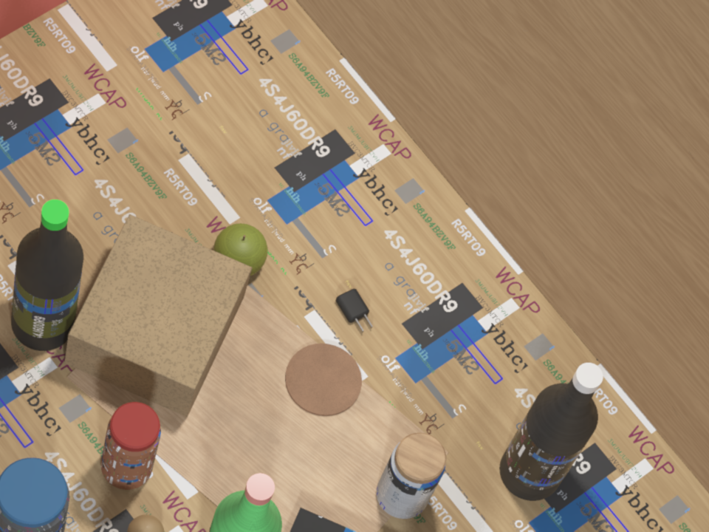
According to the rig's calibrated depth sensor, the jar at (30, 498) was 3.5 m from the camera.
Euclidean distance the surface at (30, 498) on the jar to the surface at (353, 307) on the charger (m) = 0.63
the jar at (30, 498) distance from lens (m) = 3.5
